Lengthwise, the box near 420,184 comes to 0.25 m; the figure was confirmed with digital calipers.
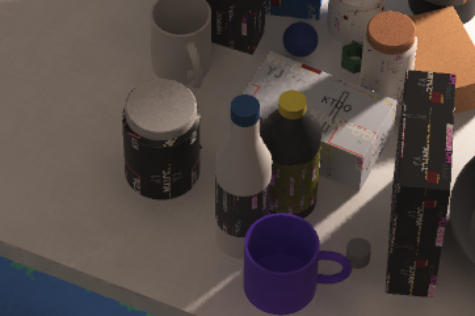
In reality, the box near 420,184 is 0.06 m wide.
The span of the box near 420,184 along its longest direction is 0.25 m.
